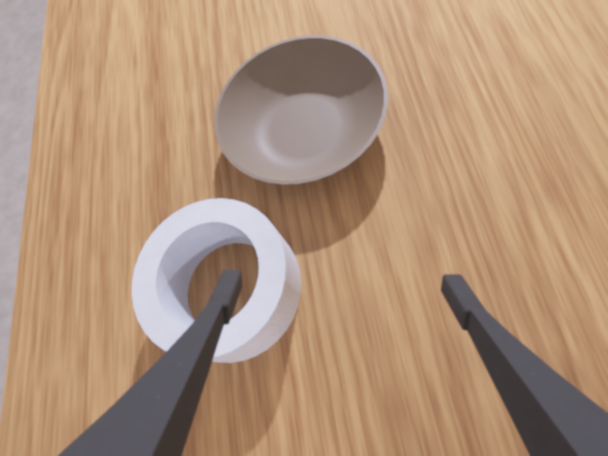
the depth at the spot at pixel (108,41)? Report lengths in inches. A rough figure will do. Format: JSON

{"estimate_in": 18}

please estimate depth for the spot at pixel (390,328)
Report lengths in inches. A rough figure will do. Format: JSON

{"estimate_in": 11}

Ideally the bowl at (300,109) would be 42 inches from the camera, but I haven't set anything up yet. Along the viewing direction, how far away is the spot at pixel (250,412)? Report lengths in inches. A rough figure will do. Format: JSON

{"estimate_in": 11}

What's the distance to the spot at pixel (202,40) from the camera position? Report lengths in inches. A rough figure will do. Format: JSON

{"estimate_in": 17}

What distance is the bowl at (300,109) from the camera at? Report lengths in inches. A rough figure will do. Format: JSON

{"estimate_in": 15}

